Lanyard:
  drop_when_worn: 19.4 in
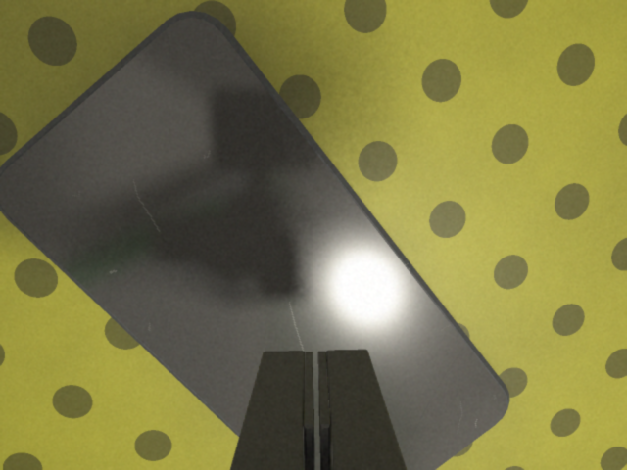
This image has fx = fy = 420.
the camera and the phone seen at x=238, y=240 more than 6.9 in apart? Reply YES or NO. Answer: NO
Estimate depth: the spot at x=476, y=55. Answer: About 4.7 in
